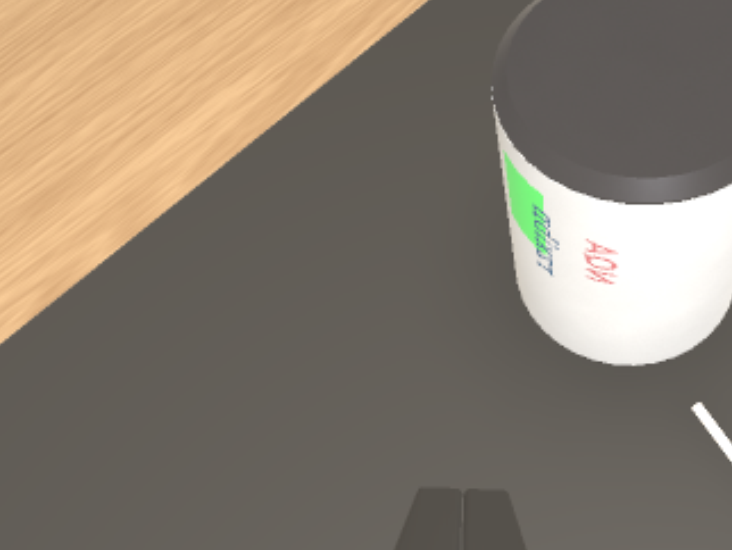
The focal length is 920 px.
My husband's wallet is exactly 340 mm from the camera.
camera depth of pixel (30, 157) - 1457 mm
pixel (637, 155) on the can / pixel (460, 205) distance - 134 mm
